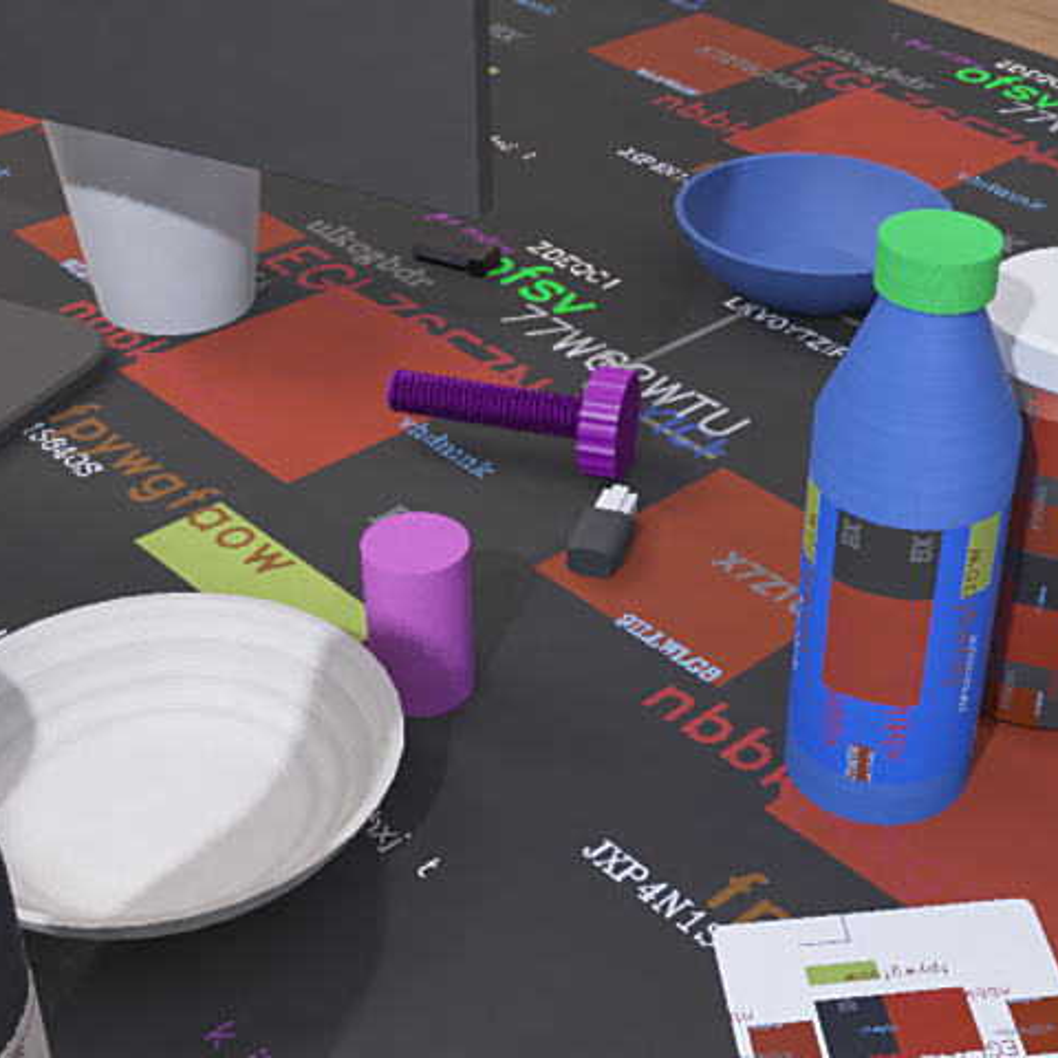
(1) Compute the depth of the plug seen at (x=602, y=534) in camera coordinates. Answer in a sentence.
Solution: The depth at the plug seen at (x=602, y=534) is 62.3 cm.
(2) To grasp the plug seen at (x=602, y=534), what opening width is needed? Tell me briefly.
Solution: For the plug seen at (x=602, y=534), the width is 1.8 cm.
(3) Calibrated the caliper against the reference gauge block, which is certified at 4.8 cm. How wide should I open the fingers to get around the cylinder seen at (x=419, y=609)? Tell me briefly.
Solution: The width of the cylinder seen at (x=419, y=609) is 2.9 cm.
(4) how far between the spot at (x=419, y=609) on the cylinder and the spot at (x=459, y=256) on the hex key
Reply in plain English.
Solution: Straight-line distance, the spot at (x=419, y=609) on the cylinder to the spot at (x=459, y=256) on the hex key: 28.7 cm.
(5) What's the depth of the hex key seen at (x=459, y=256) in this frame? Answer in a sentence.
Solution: Measured from the camera, the hex key seen at (x=459, y=256) is 79.5 cm away.
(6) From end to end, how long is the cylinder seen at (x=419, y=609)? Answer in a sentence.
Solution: The span of the cylinder seen at (x=419, y=609) along its longest direction is 5.9 cm.
